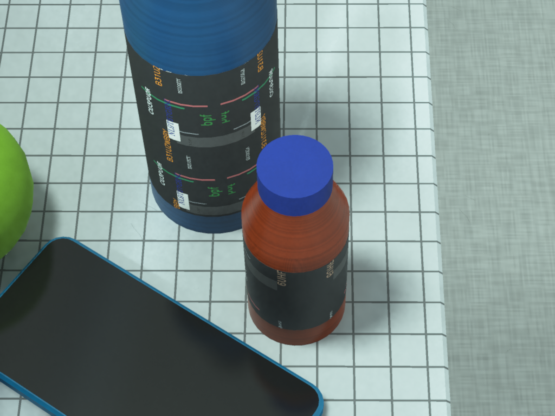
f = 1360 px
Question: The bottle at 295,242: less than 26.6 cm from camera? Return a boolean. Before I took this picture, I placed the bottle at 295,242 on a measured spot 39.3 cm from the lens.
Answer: False.

